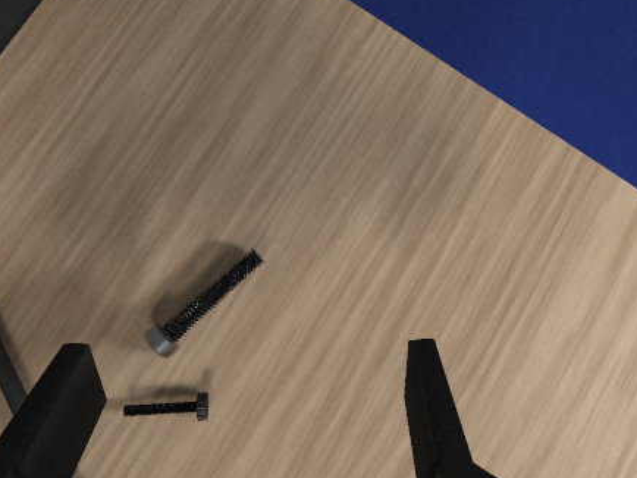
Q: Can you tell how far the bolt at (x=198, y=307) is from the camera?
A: 19.2 cm.
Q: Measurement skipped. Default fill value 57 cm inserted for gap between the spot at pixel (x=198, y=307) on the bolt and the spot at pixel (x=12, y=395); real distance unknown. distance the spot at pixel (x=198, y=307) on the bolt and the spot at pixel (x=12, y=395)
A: 6.7 cm.
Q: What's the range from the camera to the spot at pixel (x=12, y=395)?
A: 18.5 cm.
